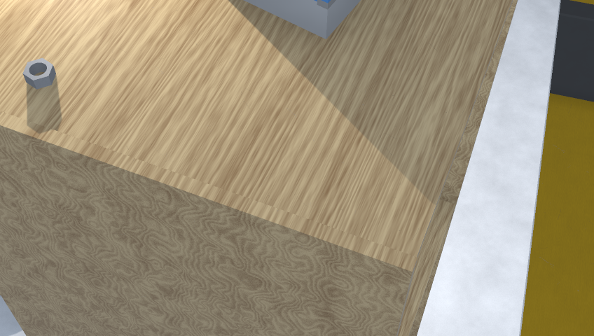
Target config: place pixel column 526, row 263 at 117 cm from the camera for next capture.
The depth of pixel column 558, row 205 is 208 cm.
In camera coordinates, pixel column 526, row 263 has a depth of 97 cm.
